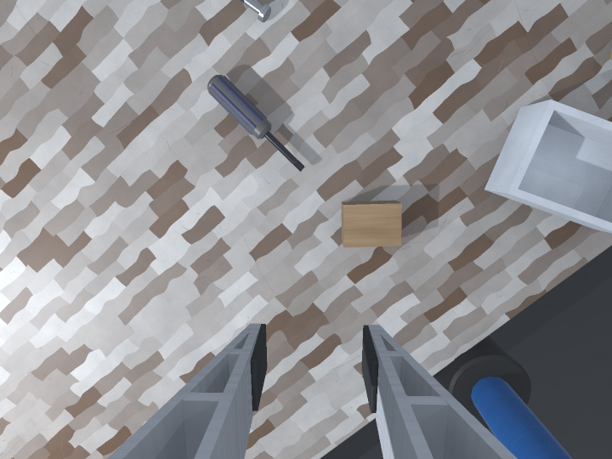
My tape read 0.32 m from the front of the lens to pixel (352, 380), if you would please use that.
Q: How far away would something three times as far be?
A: 0.96 m
